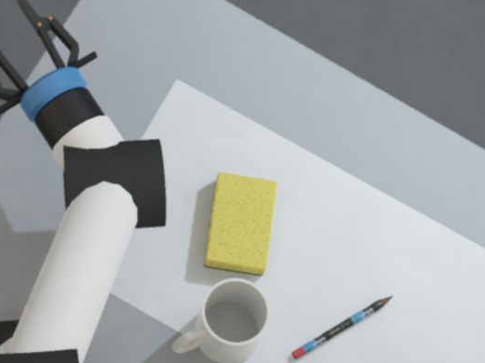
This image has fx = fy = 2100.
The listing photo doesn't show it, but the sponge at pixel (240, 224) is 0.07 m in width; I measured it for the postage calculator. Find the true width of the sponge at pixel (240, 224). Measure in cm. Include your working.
Actual size ≈ 7.0 cm (from the question)
There's nothing to calculate: the width is 7.0 cm.
